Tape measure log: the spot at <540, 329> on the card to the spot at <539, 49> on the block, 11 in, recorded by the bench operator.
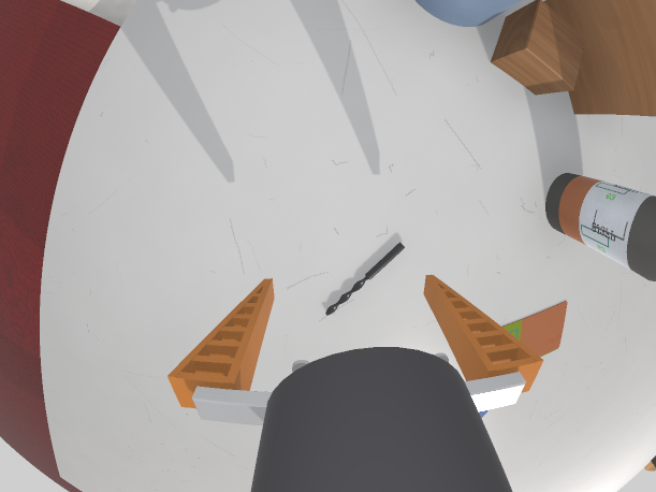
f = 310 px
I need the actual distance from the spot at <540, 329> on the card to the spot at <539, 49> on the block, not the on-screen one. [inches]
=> Straight line: 11 in.
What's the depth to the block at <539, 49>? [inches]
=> The camera is 5.6 in from the block at <539, 49>.
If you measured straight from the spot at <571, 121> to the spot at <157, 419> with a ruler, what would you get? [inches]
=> Straight line: 23 in.
